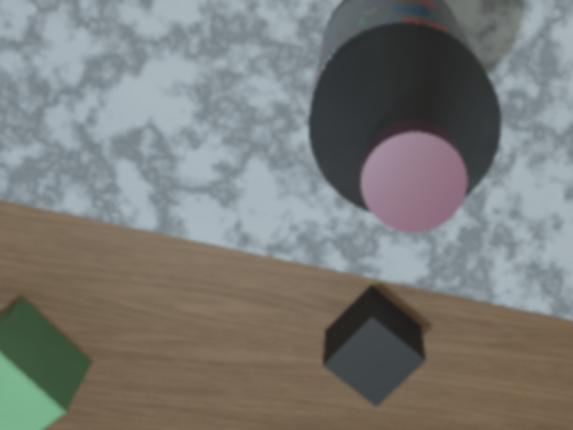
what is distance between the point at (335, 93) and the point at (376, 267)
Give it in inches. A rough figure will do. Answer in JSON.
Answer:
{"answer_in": 7}
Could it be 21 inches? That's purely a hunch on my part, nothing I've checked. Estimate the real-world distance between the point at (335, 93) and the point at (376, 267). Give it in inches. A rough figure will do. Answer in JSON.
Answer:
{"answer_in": 7}
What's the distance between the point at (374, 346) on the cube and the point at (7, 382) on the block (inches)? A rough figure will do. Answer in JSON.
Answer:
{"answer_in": 7}
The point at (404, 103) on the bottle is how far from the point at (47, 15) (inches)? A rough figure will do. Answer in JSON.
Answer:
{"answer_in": 9}
